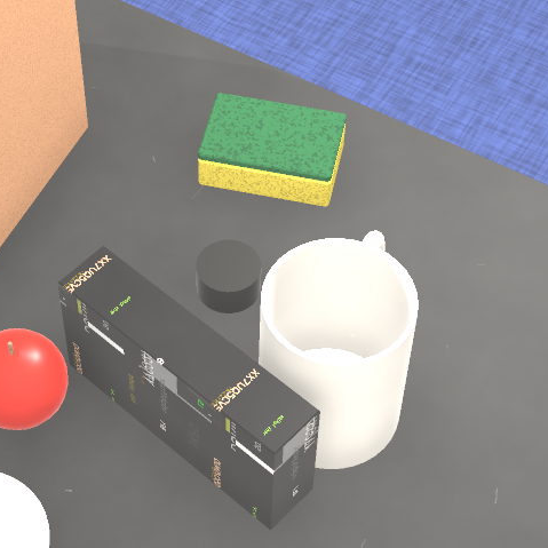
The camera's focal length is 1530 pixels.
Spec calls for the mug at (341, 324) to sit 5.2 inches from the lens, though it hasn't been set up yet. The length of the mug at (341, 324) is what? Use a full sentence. Along its longest axis, the mug at (341, 324) measures 5.4 inches.
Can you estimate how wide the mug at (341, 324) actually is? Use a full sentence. The width of the mug at (341, 324) is 3.2 inches.
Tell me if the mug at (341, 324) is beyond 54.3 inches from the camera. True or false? false
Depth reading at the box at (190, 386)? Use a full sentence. The range from the camera to the box at (190, 386) is 32.6 inches.
